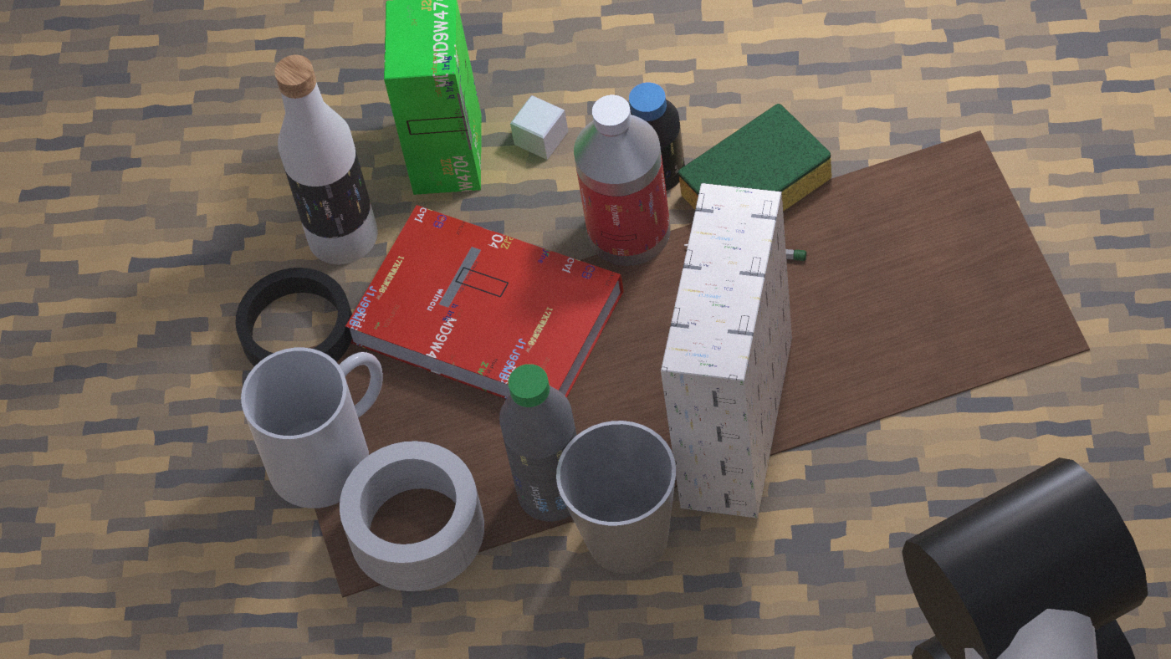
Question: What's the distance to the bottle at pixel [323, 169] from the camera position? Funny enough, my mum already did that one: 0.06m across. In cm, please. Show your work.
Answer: Physical span = 6.0 cm (from the question)
Edges: (284, 170), (355, 148)
Span in pixels = √((355 − 284)² + (170 − 148)²) = 74 px
Focal length ≈ 2950 px
Depth = focal length × physical span ÷ span in pixels = 2950 × 6.0 ÷ 74 = 239.2 cm
